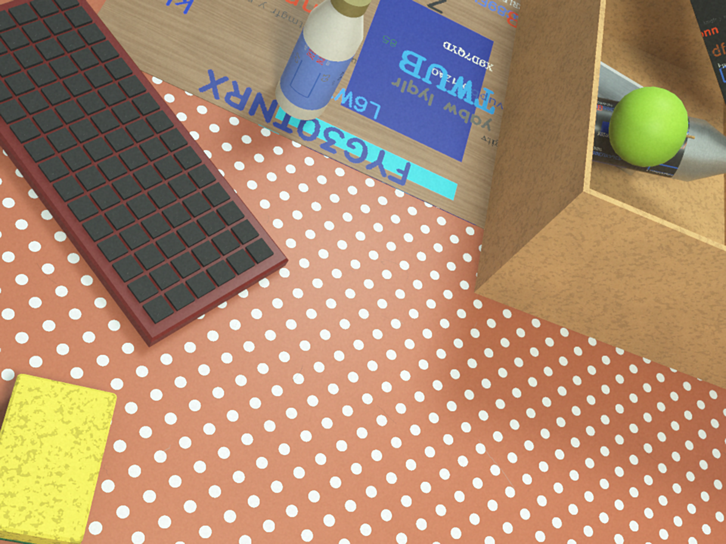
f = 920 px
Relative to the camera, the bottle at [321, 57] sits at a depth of 736 mm.
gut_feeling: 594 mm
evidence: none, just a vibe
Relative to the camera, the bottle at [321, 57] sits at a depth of 736 mm.
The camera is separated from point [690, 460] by 793 mm.
